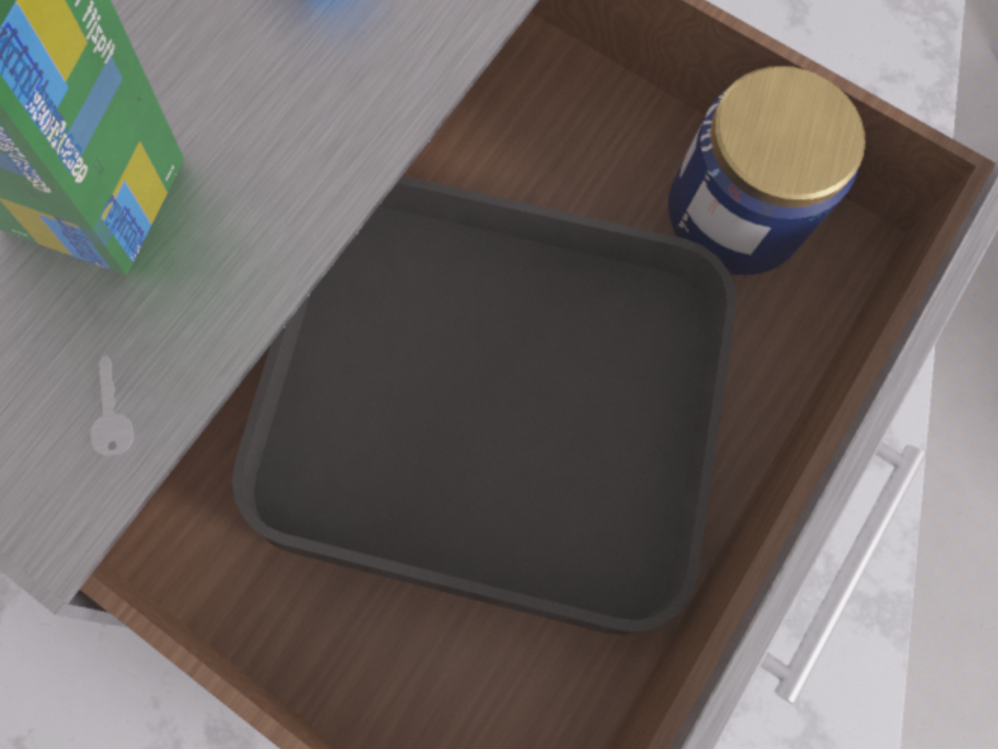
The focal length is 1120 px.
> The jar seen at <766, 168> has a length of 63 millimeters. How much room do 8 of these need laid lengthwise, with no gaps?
504 millimeters
